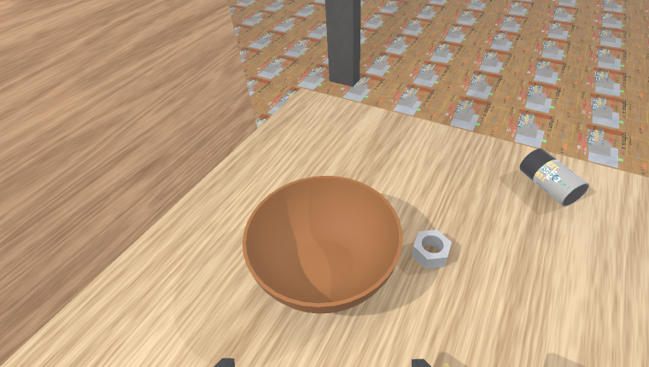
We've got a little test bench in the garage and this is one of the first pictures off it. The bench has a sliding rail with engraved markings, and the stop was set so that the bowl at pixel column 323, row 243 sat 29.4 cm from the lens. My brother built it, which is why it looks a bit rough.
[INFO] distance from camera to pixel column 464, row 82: 145.9 cm
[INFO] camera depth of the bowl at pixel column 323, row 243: 29.4 cm
